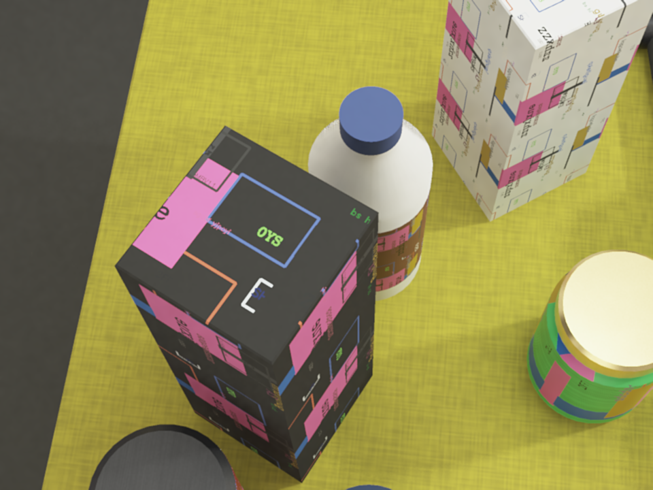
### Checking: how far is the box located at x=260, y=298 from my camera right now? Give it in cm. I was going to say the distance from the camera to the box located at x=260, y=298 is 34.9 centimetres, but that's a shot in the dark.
39.2 centimeters

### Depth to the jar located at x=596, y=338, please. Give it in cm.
50.8 centimeters

